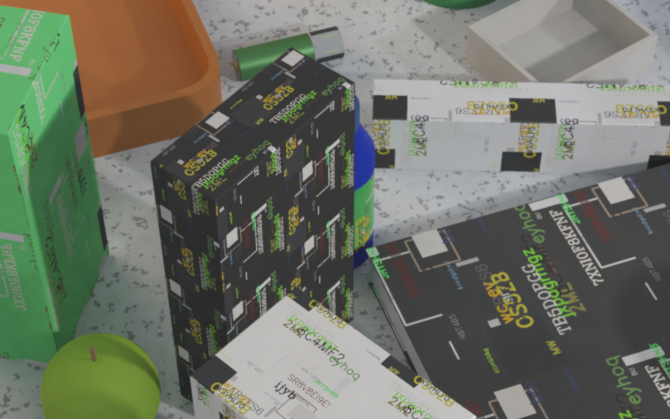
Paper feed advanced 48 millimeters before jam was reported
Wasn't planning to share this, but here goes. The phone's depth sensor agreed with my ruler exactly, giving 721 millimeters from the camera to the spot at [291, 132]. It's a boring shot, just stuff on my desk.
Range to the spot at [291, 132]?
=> 721 millimeters.
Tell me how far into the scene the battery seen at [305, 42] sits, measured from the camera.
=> 1005 millimeters.
